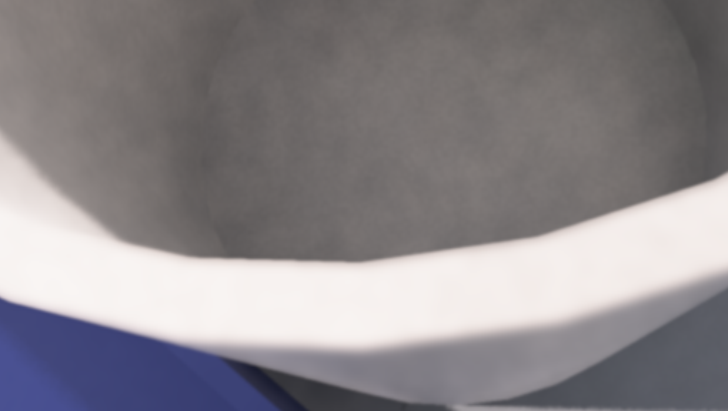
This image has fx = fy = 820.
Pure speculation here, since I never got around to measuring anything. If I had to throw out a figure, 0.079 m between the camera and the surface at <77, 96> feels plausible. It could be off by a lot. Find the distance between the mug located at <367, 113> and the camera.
approximately 0.122 m
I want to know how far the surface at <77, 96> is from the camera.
approximately 0.085 m
